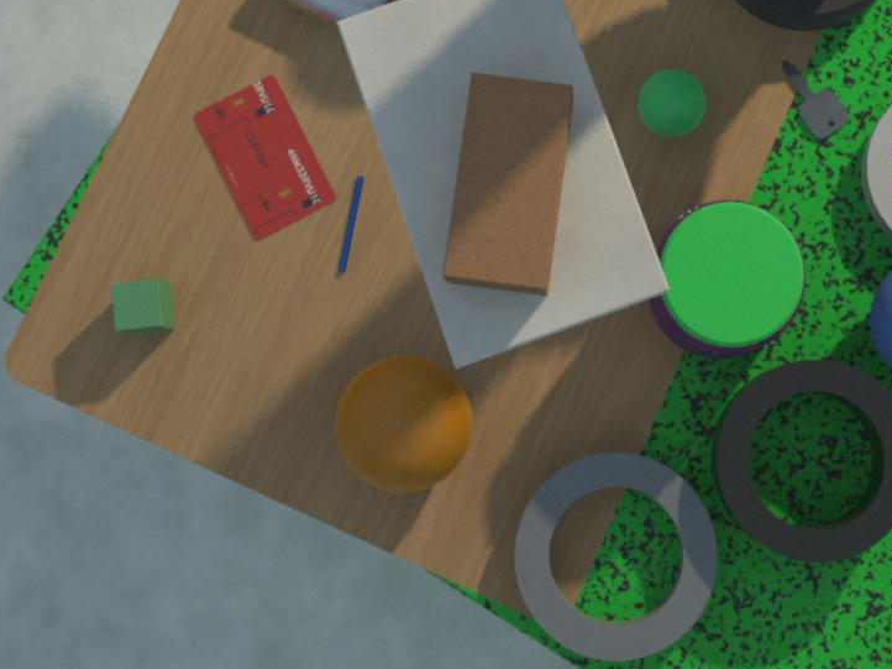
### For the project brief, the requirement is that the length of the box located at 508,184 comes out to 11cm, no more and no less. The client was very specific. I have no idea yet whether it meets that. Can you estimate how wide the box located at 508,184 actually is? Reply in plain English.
4.6cm, roughly.

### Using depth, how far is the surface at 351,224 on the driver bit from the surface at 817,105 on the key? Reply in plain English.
About 28.6cm, straight-line.

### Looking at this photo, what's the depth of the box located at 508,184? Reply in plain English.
Roughly 82.1cm from the viewpoint.

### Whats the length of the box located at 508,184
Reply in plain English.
9.2cm or so.

